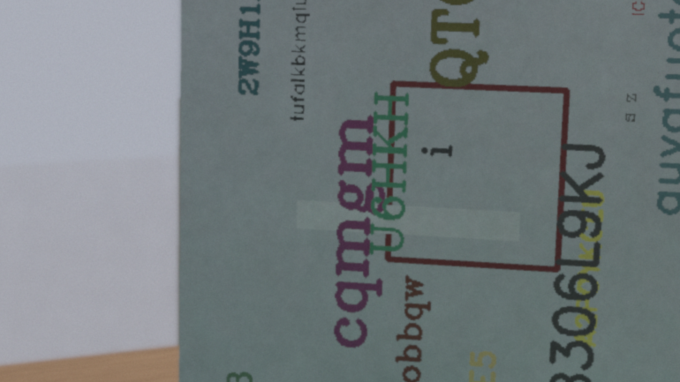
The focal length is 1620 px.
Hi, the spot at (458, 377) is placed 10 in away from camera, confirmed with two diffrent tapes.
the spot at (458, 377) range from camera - 10 in
